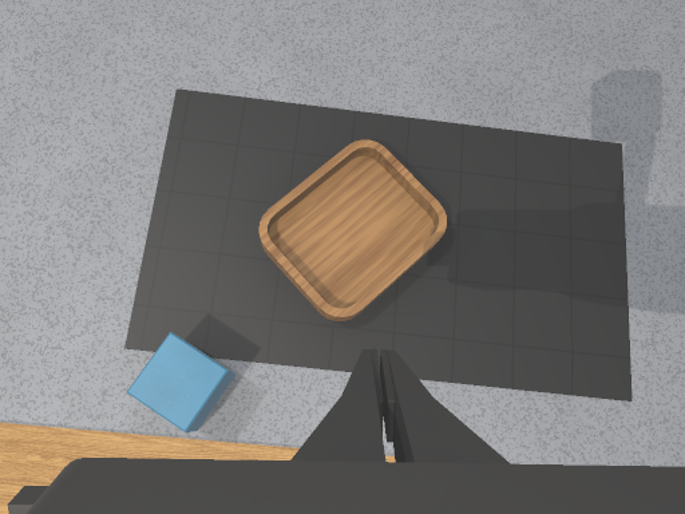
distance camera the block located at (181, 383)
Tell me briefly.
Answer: The camera is separated from the block located at (181, 383) by 34.2 centimetres.
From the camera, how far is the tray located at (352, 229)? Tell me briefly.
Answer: The z-distance from the camera to the tray located at (352, 229) is 41.8 centimetres.
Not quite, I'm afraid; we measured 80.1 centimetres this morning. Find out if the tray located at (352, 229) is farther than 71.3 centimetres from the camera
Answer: Yes.
